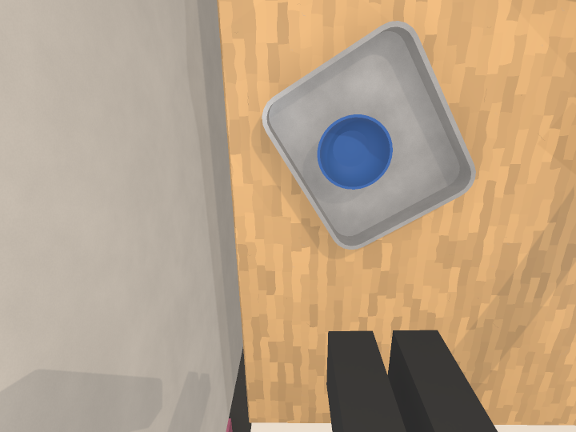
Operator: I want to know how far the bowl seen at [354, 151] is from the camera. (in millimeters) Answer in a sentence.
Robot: That's 402mm.
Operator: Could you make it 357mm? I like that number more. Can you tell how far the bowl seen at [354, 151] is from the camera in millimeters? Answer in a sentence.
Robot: I'd say 402mm.
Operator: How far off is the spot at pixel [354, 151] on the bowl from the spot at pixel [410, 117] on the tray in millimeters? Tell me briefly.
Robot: roughly 72mm
